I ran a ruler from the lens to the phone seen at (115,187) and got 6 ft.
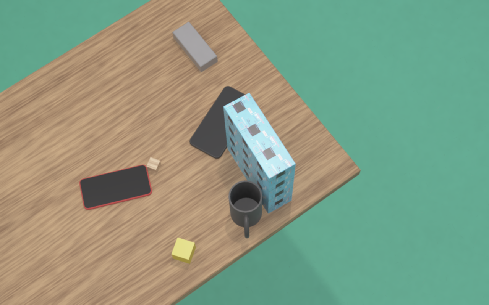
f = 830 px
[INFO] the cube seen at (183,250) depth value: 6 ft
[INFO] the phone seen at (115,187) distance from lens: 6 ft
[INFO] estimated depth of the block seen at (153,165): 6 ft
